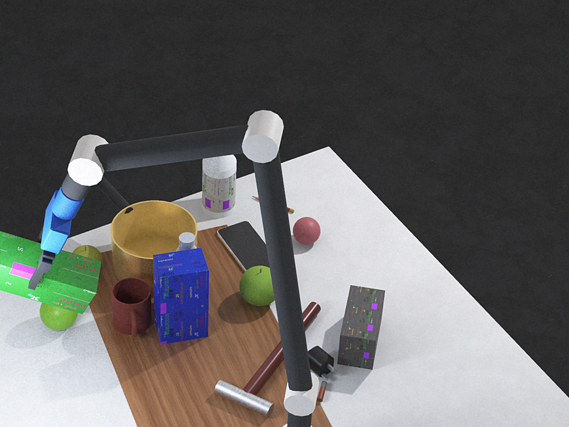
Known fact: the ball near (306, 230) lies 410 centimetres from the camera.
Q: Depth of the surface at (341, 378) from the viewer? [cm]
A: 379 centimeters
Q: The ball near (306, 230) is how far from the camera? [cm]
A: 410 centimeters
